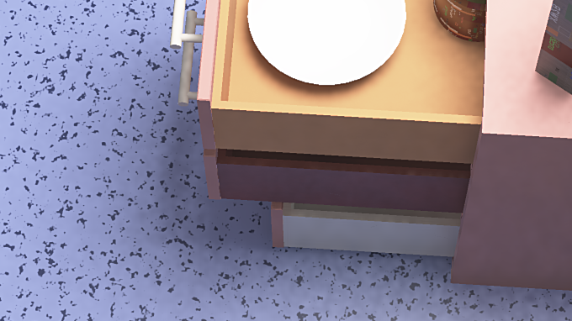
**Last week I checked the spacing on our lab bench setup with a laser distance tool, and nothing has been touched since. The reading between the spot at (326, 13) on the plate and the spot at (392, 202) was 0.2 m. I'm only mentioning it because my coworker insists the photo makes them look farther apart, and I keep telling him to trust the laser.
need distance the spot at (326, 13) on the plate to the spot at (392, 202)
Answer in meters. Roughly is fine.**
0.2 m

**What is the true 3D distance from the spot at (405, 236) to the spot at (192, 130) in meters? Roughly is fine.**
about 0.3 m

